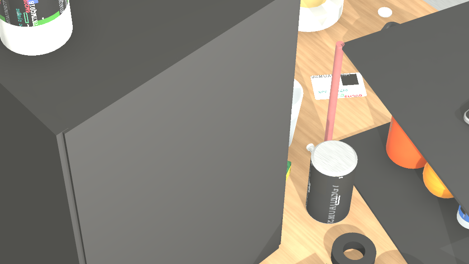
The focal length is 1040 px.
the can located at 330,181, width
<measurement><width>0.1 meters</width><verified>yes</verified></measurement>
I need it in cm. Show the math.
Actual size ~ 10.0 cm (as stated)
There's nothing to calculate: the width is 10.0 cm.
